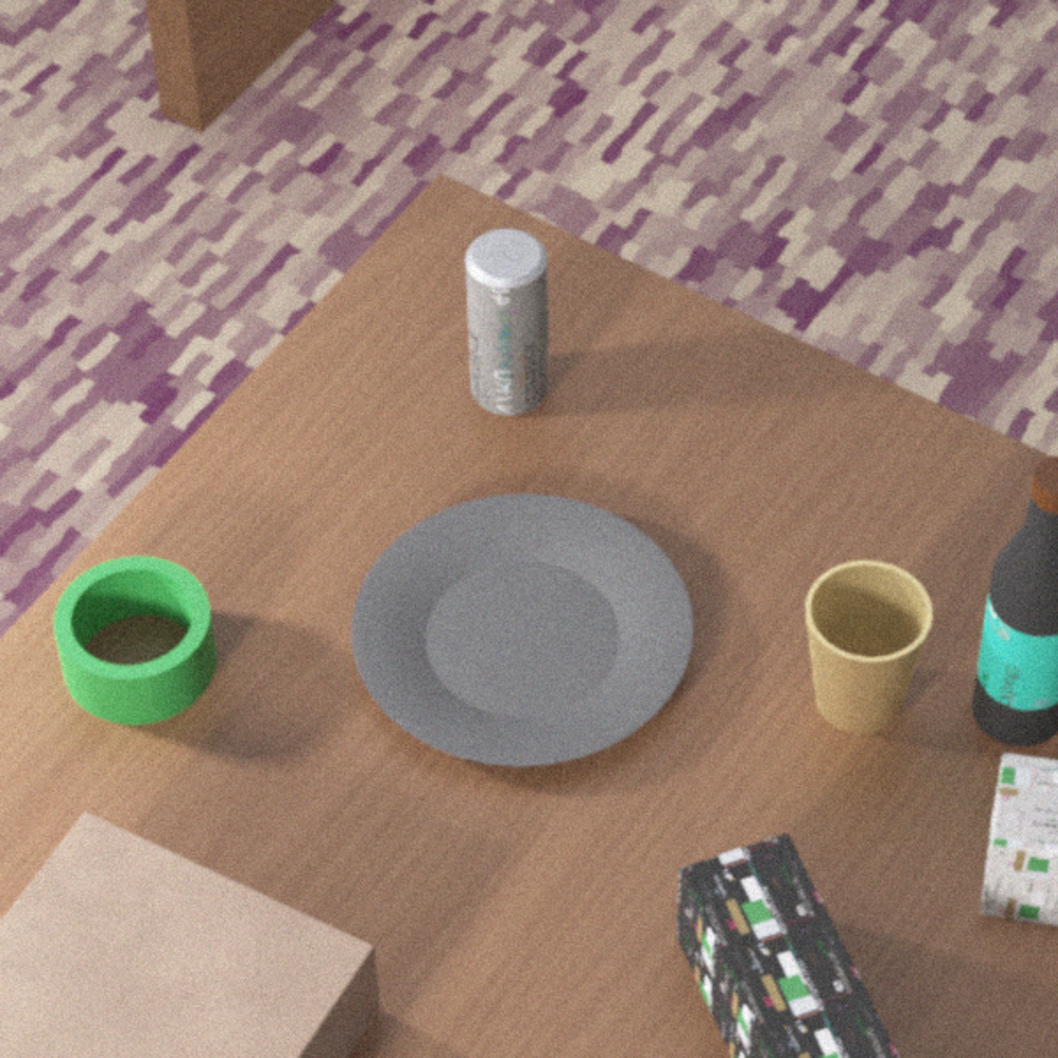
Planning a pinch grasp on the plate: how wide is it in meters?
0.2 m

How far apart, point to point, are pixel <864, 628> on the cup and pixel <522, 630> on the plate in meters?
0.2 m

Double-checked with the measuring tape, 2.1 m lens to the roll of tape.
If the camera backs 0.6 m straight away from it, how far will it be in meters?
2.7 m

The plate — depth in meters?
2.1 m

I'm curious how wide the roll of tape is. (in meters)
0.1 m

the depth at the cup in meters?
2.1 m

